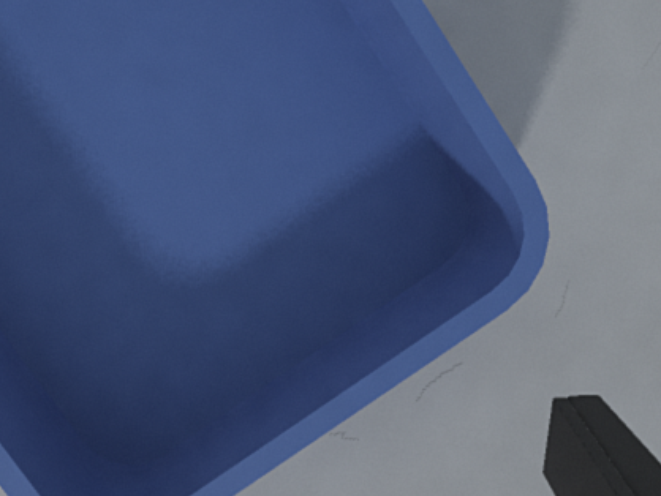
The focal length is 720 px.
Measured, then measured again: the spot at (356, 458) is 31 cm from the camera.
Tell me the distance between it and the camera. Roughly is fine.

31 cm

